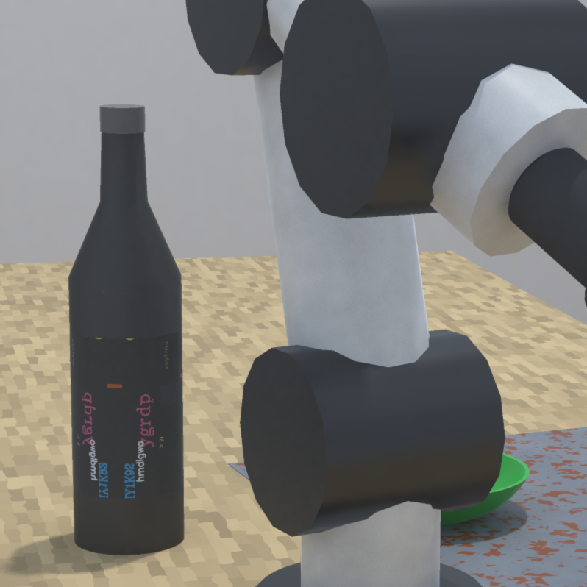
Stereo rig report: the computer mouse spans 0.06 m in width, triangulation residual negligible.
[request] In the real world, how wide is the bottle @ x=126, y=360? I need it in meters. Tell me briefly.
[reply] It measures about 0.08 m.
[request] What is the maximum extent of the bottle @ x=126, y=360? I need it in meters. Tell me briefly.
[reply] Looks like 0.3 m.
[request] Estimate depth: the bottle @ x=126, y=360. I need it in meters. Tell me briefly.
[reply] About 1.31 m.
